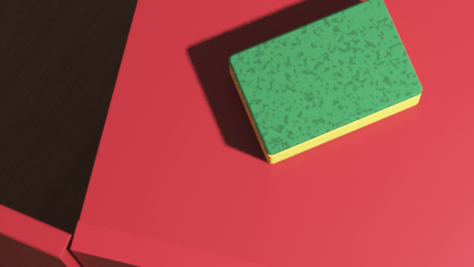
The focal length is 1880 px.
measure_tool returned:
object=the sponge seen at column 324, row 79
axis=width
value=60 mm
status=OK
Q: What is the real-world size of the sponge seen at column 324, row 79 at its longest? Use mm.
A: 88 mm
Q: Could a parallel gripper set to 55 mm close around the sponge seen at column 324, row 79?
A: no
